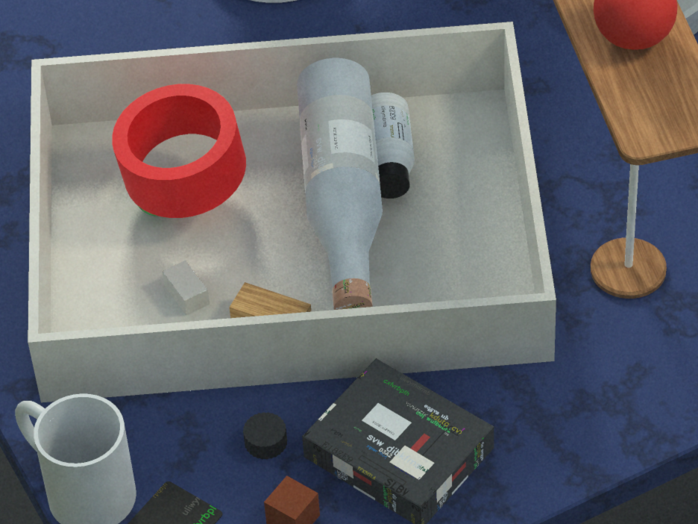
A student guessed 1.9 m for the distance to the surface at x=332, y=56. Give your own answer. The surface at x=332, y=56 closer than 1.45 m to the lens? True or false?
false
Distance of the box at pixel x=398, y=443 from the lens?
1.97 m
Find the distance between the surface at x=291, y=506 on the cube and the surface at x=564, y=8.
0.42 m
